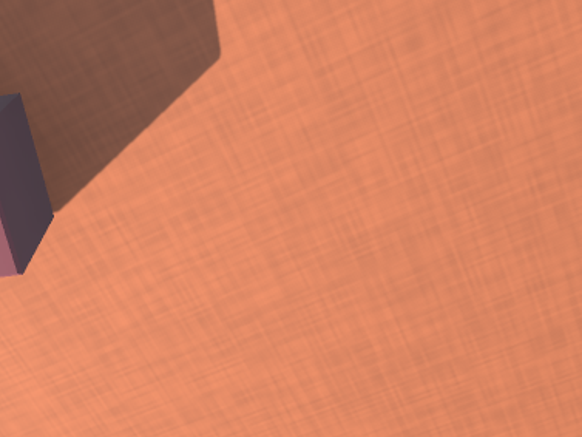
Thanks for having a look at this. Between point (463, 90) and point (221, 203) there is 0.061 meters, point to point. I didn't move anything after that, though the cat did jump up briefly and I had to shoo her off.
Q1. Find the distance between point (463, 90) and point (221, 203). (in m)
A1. 0.061 m

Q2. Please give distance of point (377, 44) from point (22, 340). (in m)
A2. 0.118 m

